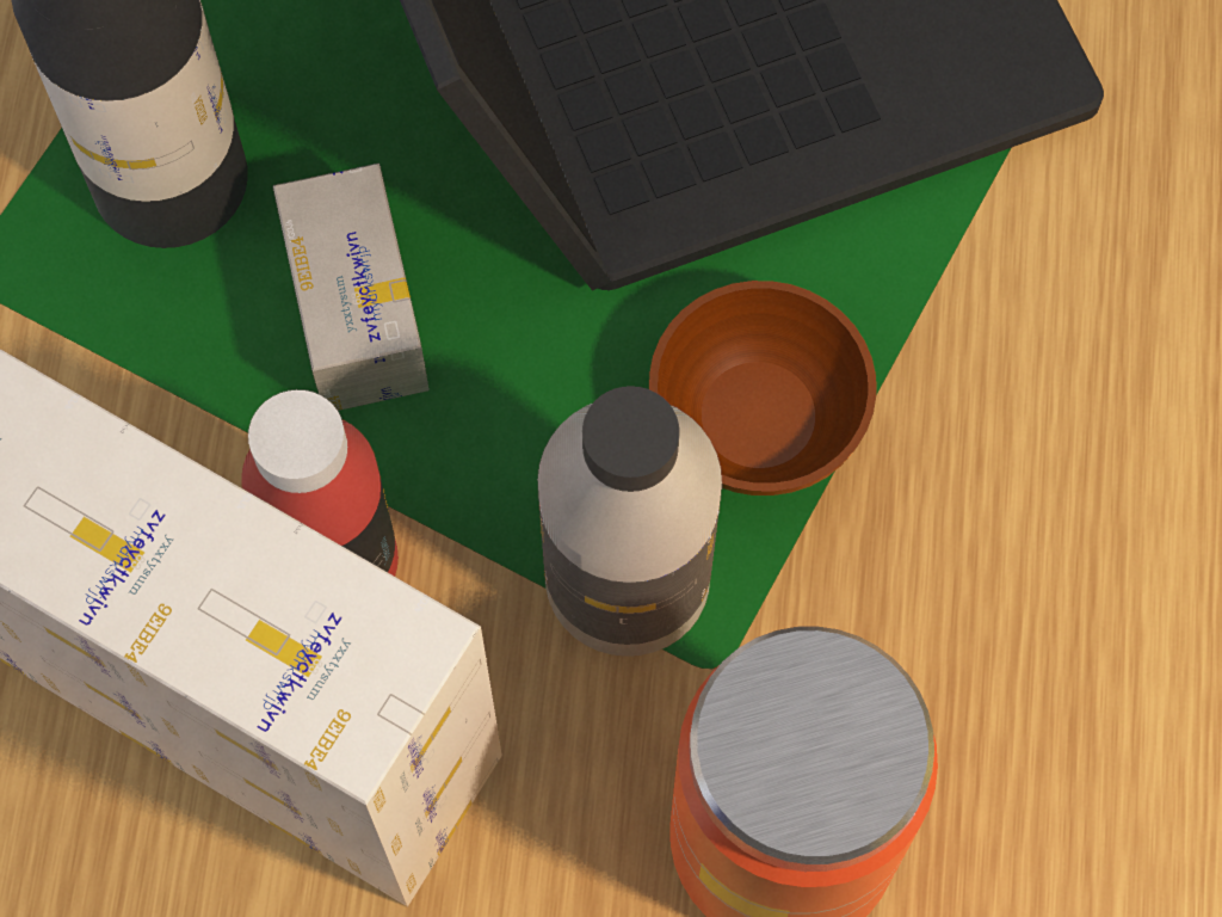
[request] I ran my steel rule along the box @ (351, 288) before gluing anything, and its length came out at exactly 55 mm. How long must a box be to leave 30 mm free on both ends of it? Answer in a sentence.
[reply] That comes to 115 mm.
